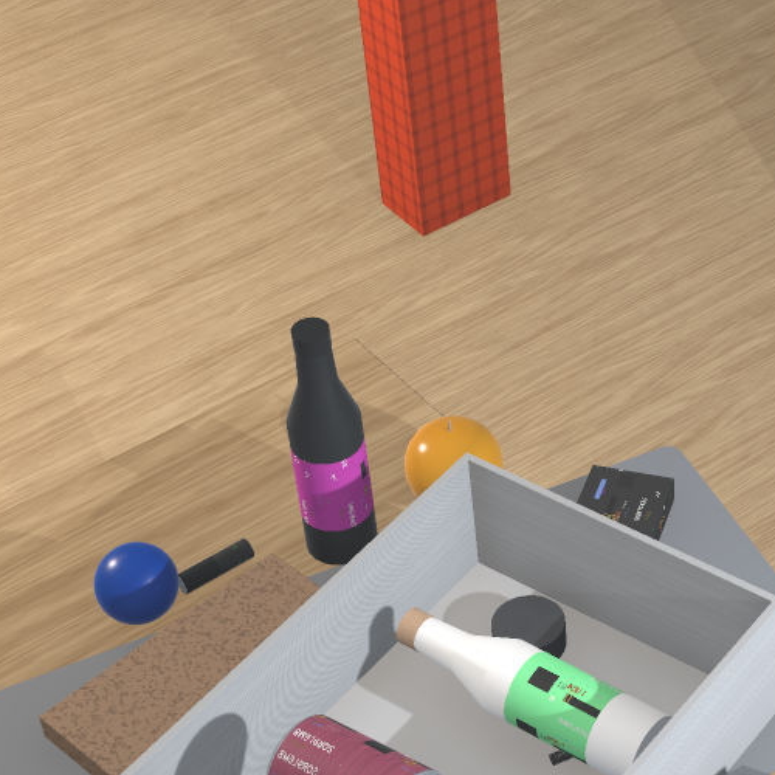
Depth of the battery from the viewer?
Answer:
6 feet.
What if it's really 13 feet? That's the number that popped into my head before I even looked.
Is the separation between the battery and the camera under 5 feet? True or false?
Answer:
False.
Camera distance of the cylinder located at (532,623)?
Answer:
6 feet.
